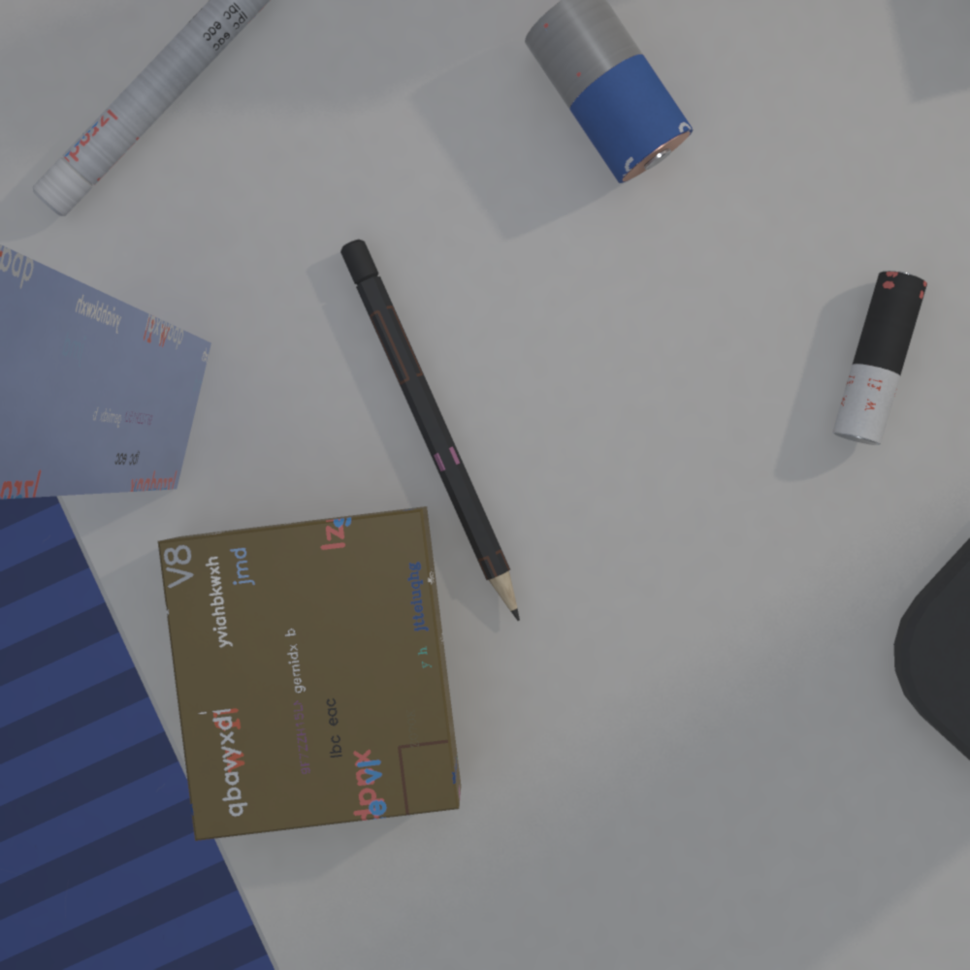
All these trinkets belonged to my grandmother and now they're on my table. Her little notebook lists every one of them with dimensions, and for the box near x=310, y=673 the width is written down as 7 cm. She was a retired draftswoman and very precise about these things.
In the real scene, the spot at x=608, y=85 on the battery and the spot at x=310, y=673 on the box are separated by 17 cm, point to point.
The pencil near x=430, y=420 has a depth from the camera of 33 cm.
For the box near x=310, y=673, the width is 7 cm.
